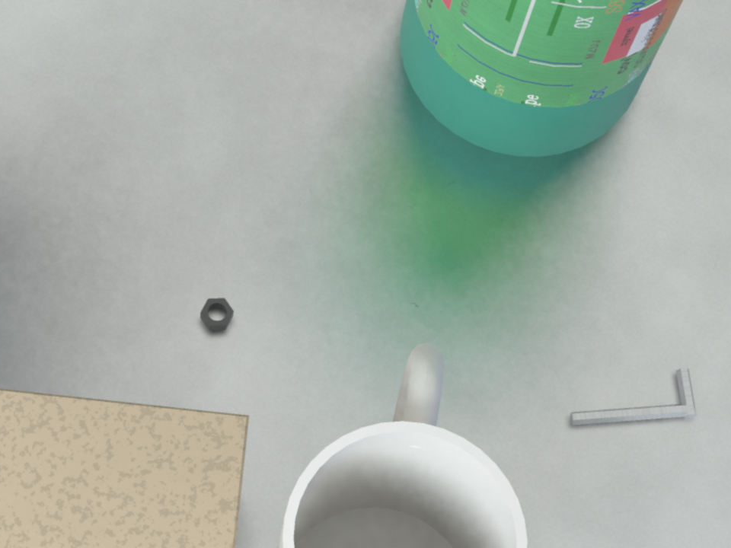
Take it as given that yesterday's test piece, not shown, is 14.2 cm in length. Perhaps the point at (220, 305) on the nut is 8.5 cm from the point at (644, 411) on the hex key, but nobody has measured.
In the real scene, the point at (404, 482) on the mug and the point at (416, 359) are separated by 4.5 cm, point to point.
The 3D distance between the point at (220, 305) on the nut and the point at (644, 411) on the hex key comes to 14.5 cm.
